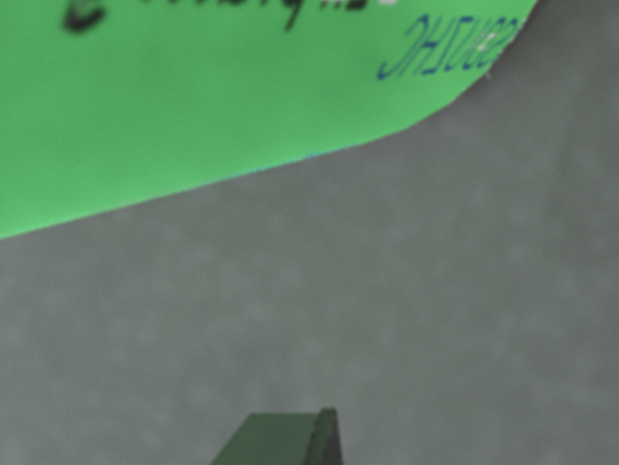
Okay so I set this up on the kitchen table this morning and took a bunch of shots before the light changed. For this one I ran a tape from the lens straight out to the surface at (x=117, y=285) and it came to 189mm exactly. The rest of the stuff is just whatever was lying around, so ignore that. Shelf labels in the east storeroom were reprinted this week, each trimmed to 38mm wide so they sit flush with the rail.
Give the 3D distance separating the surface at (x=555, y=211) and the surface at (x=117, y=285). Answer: 81mm
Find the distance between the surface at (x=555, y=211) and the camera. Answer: That's 151mm.
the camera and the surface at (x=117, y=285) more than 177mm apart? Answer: Yes.
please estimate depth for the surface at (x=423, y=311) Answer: The camera is 164mm from the surface at (x=423, y=311).
